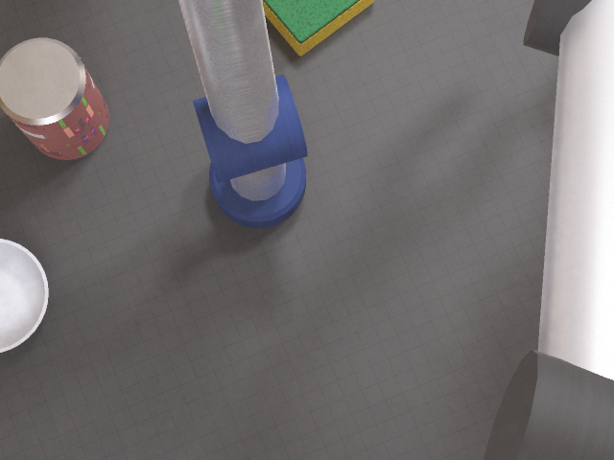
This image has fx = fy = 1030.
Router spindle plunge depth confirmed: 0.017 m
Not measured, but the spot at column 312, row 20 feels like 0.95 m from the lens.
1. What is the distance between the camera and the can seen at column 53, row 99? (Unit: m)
0.816 m, roughly.
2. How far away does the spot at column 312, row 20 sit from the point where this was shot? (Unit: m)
Somewhere near 0.91 m.
